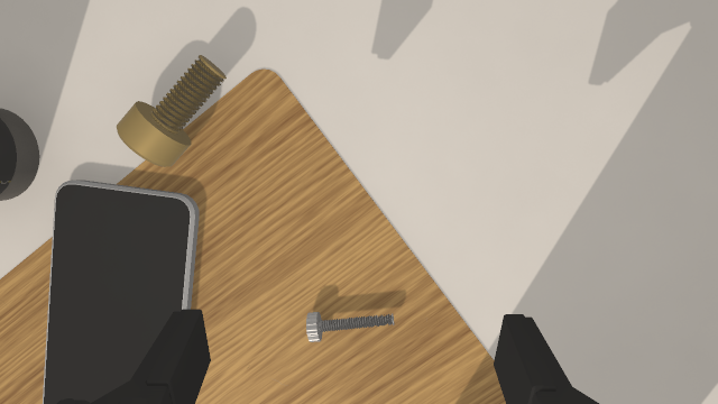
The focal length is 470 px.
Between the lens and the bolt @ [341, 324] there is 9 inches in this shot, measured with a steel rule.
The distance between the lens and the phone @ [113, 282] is 9 inches.
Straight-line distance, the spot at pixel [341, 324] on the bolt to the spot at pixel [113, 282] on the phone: 5 inches.
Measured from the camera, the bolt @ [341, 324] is 9 inches away.
